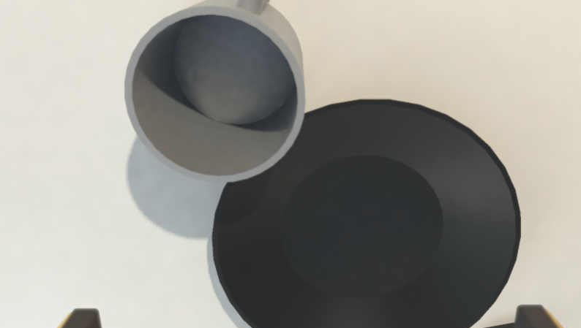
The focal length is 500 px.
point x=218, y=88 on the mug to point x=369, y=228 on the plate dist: 120mm
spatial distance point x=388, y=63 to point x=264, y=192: 98mm
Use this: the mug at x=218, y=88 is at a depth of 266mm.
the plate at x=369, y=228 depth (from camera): 297mm
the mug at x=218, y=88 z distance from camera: 266mm
